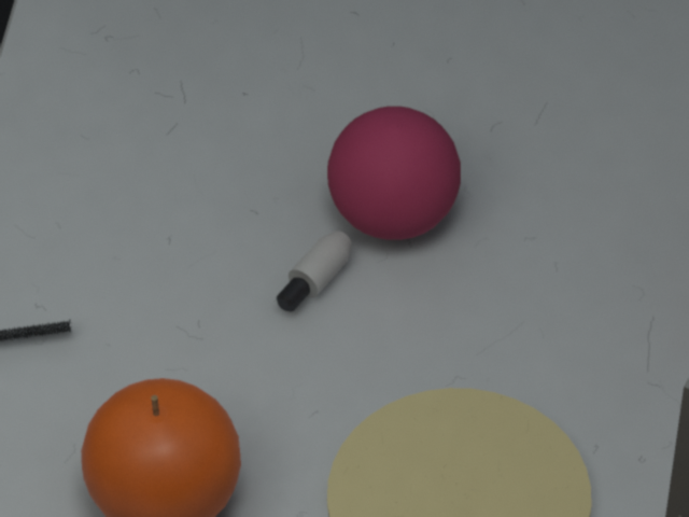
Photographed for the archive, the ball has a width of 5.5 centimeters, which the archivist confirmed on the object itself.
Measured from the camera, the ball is 108.3 centimeters away.
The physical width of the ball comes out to 5.5 centimeters.
